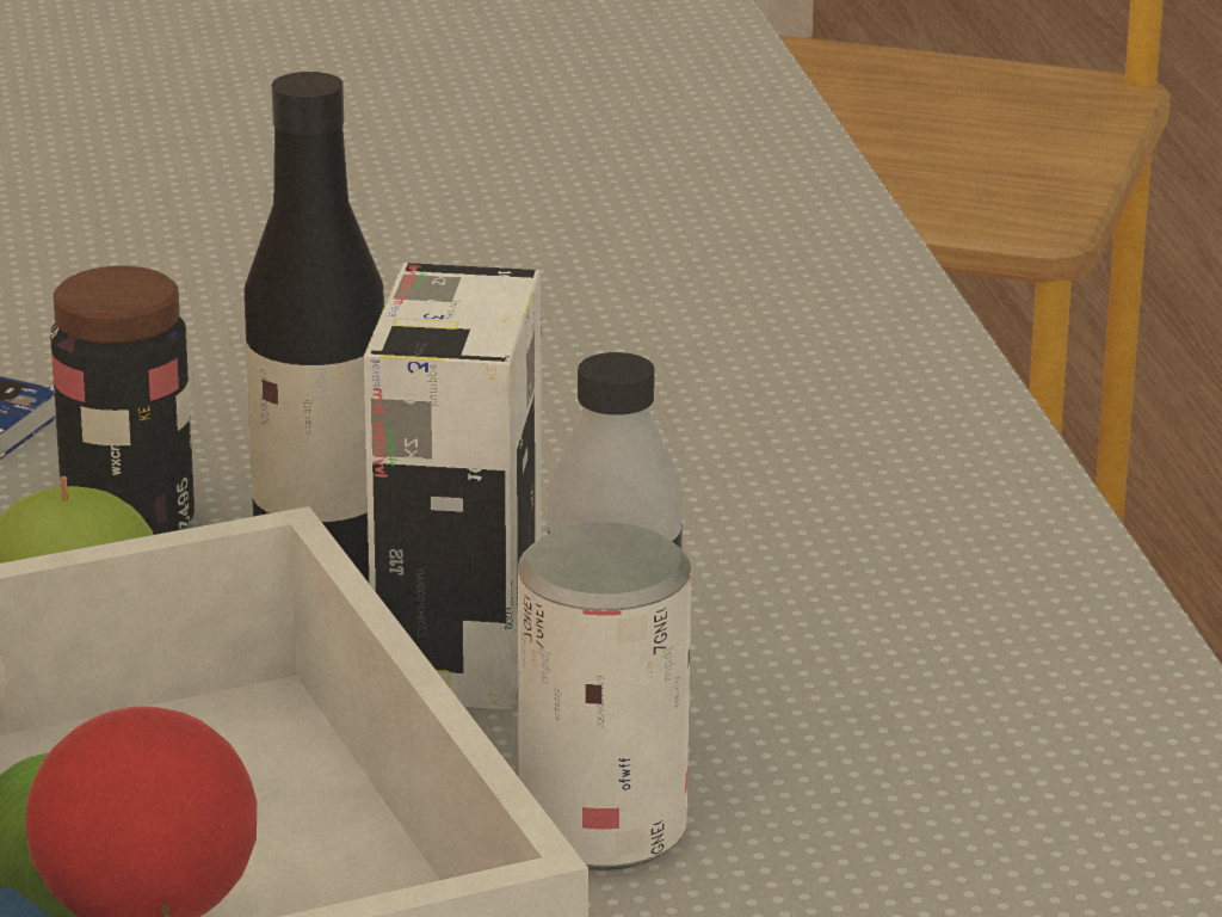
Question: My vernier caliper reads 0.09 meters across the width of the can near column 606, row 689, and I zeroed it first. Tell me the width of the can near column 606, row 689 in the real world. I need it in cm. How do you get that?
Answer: True size ≈ 9.0 cm (given)
Answer: 9.0 cm
